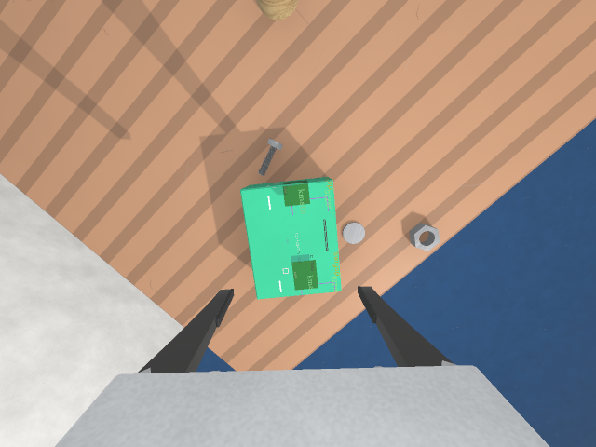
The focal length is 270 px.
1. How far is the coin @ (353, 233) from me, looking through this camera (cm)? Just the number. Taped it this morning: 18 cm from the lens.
18
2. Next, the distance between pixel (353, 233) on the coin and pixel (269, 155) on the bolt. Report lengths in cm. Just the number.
7.4
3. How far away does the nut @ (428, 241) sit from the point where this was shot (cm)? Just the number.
17.9
